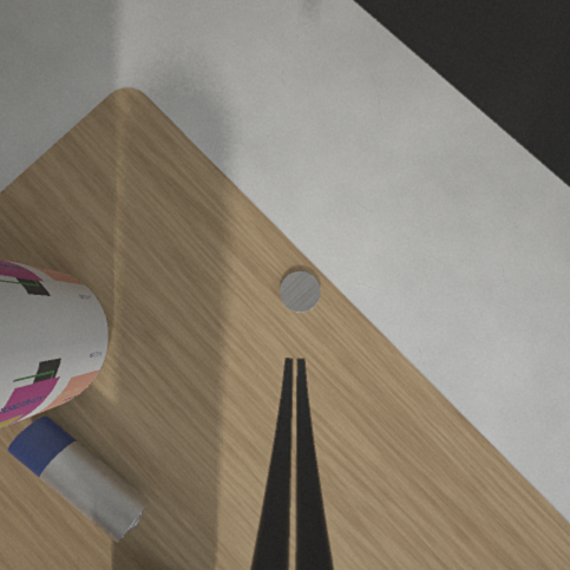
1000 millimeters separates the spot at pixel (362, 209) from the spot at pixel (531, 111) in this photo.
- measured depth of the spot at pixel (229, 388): 181 millimeters
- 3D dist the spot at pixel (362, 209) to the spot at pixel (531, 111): 1000 millimeters
